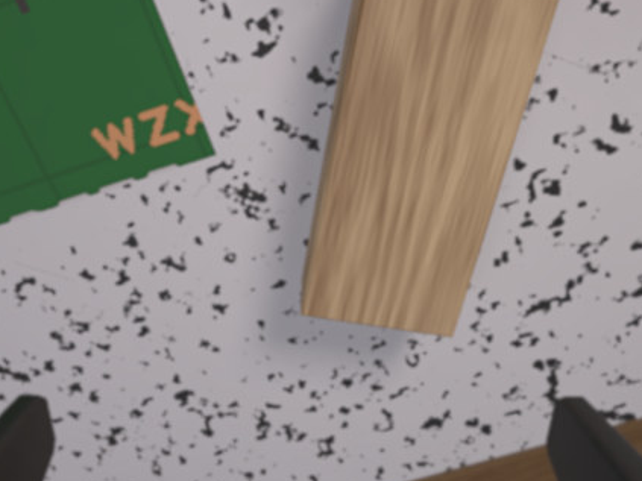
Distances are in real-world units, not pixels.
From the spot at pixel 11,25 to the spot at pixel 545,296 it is 21 centimeters.
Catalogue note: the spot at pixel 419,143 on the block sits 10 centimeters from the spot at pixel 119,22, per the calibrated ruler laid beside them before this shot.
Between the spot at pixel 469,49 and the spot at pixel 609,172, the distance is 7.8 centimeters.
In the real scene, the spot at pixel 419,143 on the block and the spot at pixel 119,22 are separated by 10 centimeters, point to point.
